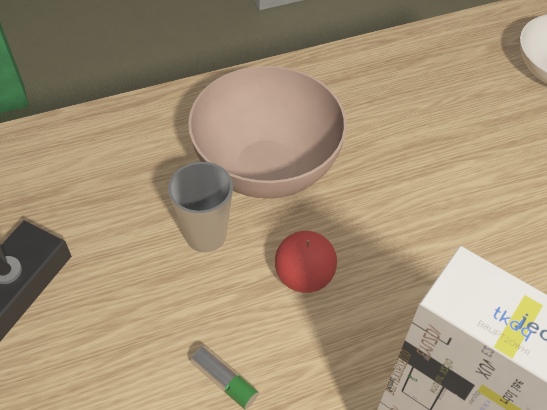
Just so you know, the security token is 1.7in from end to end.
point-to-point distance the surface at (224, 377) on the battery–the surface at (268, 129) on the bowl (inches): 12.8
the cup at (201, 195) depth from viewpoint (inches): 29.4
